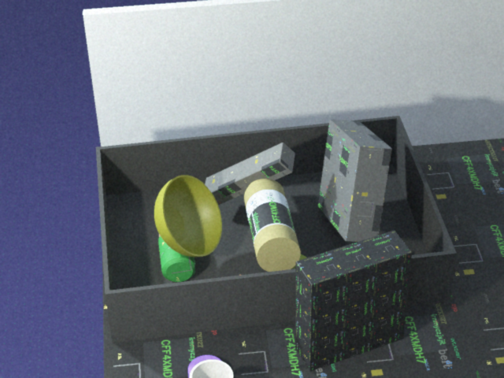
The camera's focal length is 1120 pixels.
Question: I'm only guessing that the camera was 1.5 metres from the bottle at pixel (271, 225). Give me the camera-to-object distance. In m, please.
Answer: 1.9

